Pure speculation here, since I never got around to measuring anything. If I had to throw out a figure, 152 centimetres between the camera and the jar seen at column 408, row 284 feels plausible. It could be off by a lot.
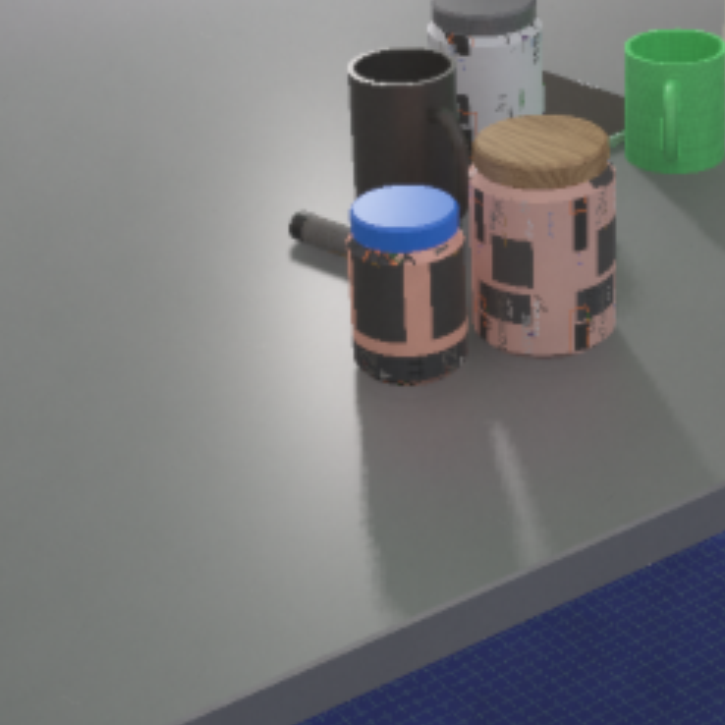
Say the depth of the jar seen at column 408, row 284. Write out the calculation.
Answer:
True size ≈ 6.1 cm
Edge pixels: (349, 287), (464, 283)
Size in pixels = √((464 − 349)² + (287 − 283)²) = 115 px
Focal length ≈ 2220 px
Depth = focal length × true size ÷ size in pixels = 2220 × 6.1 ÷ 115 = 117.8 cm
